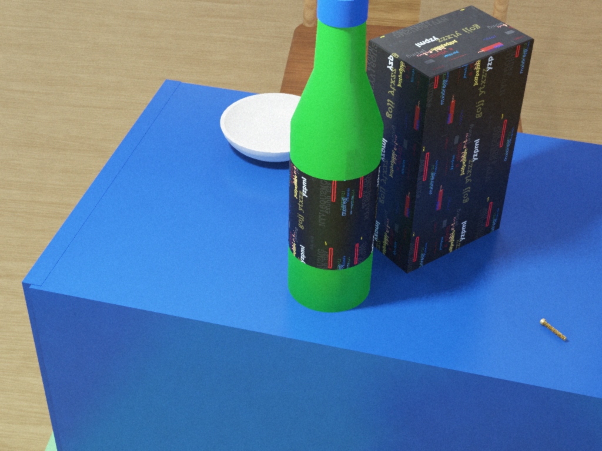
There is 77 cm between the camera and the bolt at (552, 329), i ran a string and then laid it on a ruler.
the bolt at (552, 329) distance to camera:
77 cm
